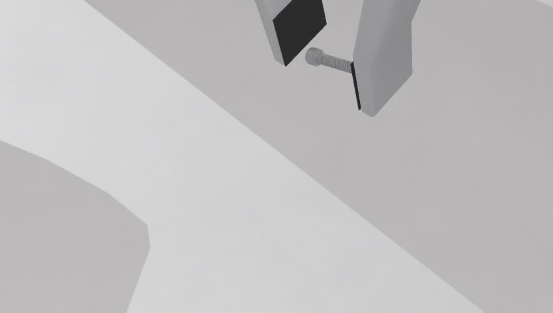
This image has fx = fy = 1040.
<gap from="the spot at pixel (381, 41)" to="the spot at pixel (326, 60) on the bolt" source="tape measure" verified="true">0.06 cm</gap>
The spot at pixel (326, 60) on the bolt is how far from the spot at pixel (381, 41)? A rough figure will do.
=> 0.06 cm can't be right. It looks like about 0.06 m.
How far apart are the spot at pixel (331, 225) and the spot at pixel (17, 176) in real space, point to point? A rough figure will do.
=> approximately 0.14 m
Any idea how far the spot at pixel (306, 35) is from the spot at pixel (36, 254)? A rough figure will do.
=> approximately 0.15 m
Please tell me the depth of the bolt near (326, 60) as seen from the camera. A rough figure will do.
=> approximately 0.36 m
